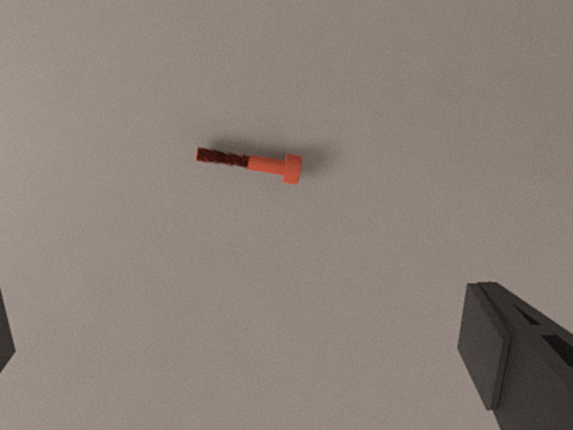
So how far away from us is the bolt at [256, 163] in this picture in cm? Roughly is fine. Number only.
20
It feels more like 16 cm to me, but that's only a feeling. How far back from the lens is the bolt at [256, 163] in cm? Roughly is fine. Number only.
20
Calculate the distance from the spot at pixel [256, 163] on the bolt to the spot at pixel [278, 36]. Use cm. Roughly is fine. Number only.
5
